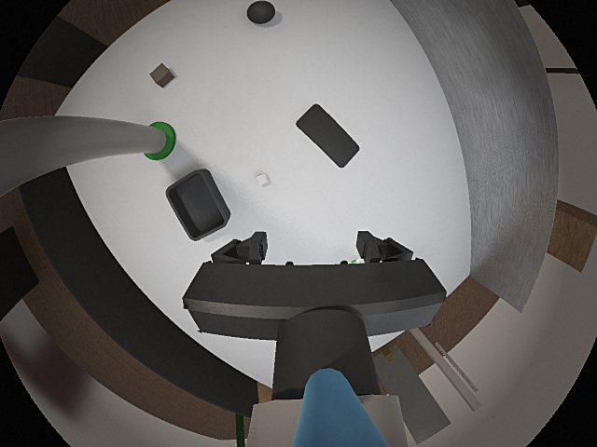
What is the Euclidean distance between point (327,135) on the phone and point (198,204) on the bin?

0.34 m

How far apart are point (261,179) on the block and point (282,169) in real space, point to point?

0.05 m

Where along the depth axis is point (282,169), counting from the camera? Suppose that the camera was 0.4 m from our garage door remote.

0.43 m

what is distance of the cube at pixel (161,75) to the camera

0.27 m

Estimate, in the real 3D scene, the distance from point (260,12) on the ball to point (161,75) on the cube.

0.26 m

